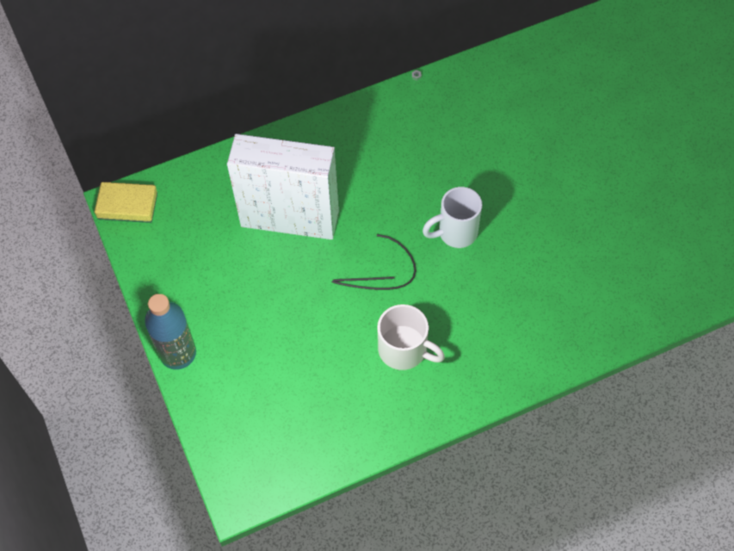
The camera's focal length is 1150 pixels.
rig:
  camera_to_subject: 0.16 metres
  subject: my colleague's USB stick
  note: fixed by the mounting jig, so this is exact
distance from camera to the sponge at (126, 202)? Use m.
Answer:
2.02
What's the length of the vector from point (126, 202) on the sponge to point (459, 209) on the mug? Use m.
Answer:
0.58
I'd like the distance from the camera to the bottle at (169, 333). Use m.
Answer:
1.78
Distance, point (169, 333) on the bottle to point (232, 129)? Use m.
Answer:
1.01
